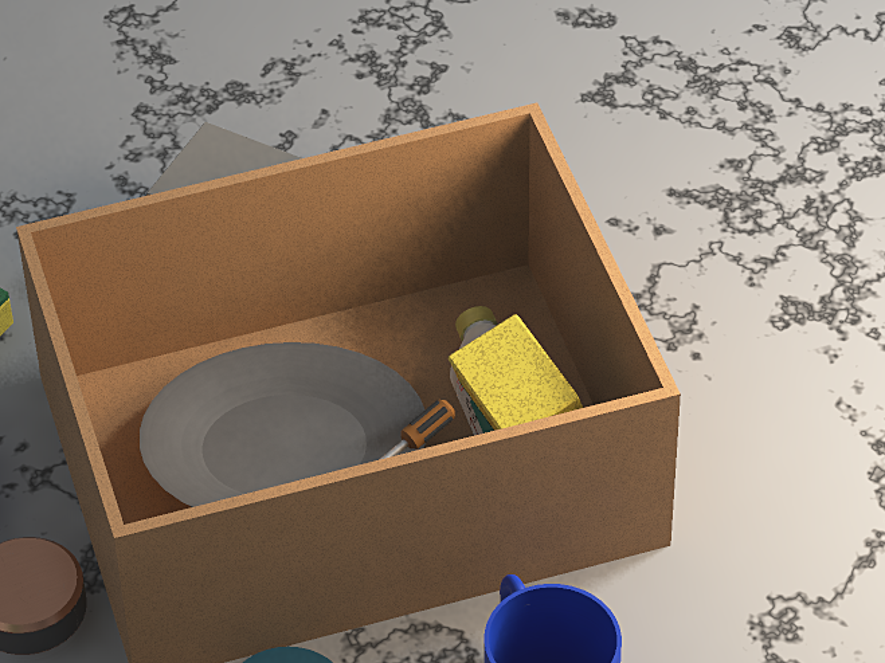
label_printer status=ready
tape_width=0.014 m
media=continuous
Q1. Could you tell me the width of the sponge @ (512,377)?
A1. The sponge @ (512,377): about 0.06 m.

